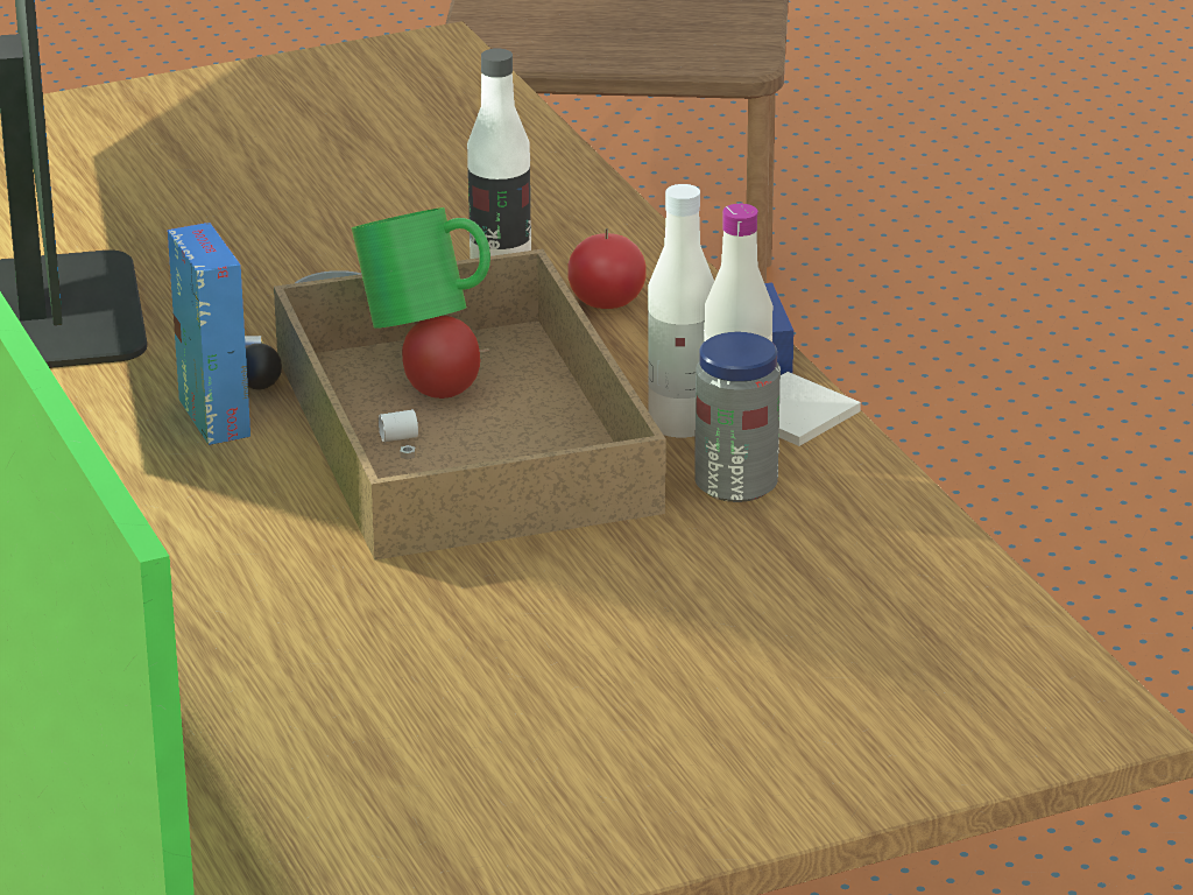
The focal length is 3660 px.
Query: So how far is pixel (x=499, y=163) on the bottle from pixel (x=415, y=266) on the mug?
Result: Estimated: 22 centimetres.
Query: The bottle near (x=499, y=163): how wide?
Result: Somewhere near 6 centimetres.
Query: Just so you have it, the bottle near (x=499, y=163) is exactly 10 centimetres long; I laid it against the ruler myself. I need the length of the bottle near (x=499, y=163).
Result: It's 10 centimetres.
